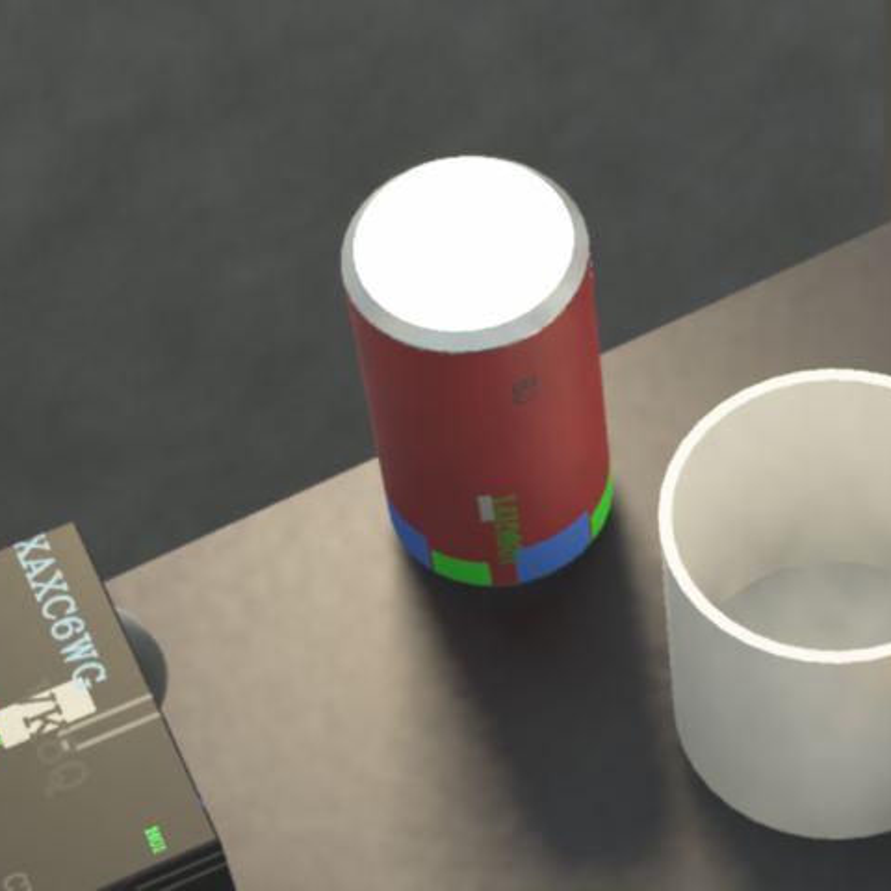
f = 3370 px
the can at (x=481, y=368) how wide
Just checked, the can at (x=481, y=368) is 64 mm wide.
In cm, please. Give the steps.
Actual span ≈ 6.4 cm (given)
So the width is 6.4 cm.
